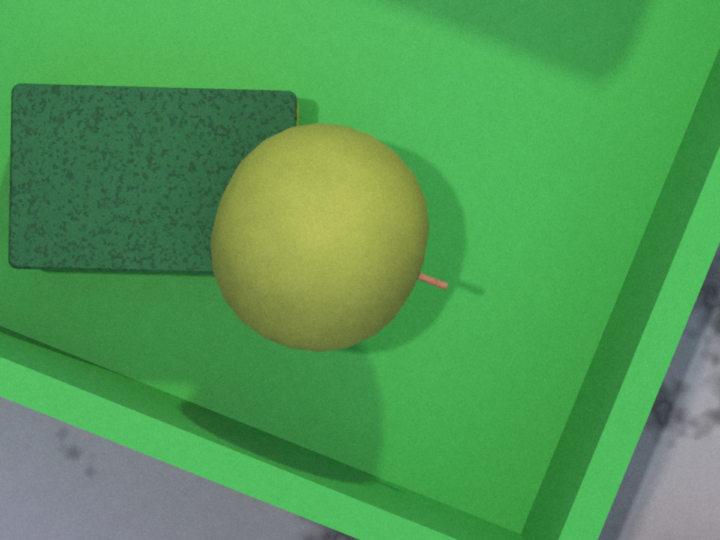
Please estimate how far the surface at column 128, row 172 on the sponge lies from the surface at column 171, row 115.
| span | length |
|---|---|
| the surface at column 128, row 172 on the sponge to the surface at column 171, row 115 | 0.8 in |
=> 0.8 in
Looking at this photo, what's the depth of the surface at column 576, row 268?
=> 21.1 in
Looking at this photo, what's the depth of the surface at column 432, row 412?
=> 21.1 in
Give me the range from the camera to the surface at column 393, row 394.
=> 21.1 in
